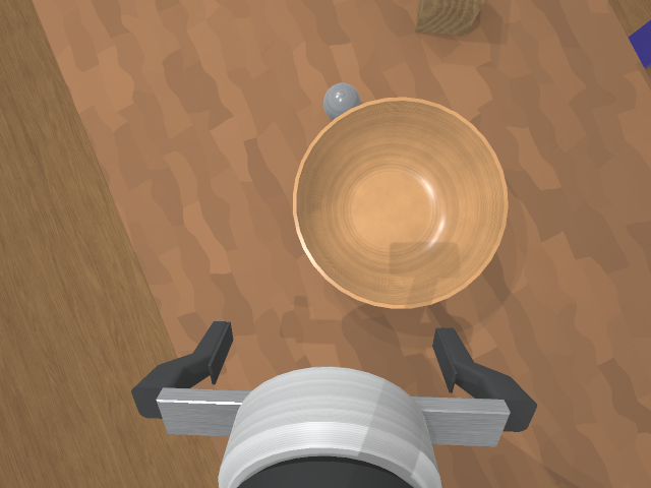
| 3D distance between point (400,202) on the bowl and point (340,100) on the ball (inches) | 4.2 |
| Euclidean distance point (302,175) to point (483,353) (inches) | 9.2 |
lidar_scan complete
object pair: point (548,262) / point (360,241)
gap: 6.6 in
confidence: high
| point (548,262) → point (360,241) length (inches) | 6.6 |
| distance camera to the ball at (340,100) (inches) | 10.6 |
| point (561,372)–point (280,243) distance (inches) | 10.8 |
